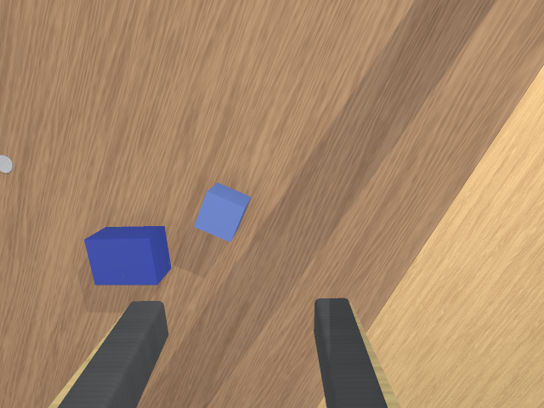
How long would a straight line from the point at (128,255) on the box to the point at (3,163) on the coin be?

22.5 centimetres

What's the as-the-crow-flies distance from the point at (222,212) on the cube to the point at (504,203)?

132.7 centimetres

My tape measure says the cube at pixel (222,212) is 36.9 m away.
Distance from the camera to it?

That 36.9 m doesn't fit this picture. I'd estimate 36.9 centimetres.

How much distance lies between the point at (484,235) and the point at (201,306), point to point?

128.7 centimetres

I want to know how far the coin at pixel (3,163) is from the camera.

42.8 centimetres

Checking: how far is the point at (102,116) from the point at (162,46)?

12.1 centimetres

